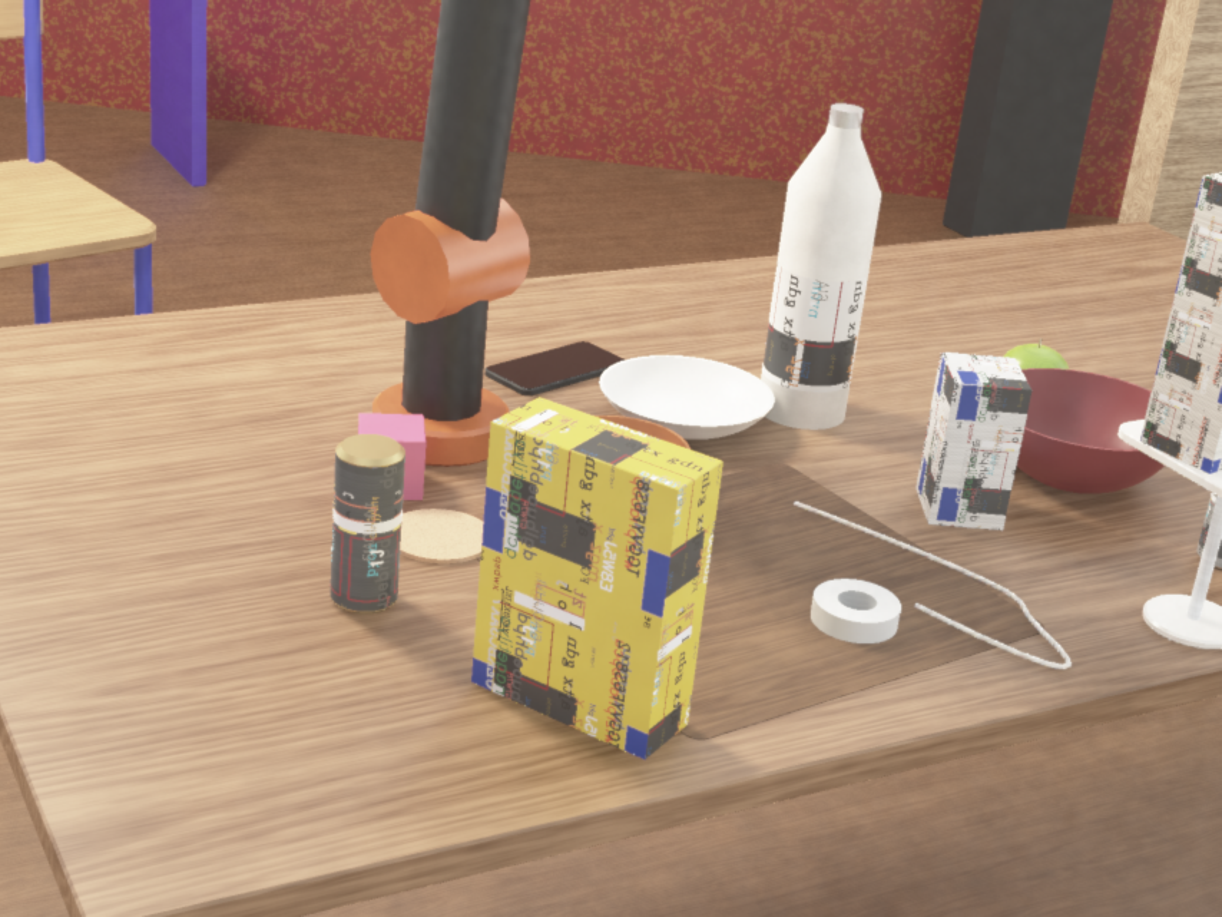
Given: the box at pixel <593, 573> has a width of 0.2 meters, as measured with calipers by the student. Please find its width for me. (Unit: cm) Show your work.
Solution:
Real span = 20.0 cm (given)
Answer: 20.0 cm
